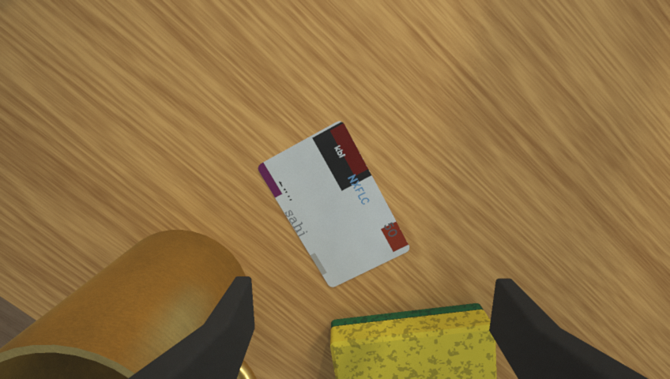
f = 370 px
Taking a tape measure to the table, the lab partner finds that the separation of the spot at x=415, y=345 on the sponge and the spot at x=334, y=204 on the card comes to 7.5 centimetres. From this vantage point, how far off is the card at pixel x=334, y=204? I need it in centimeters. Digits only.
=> 17.4
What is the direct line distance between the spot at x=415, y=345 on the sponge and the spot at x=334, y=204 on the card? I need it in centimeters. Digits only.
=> 7.5
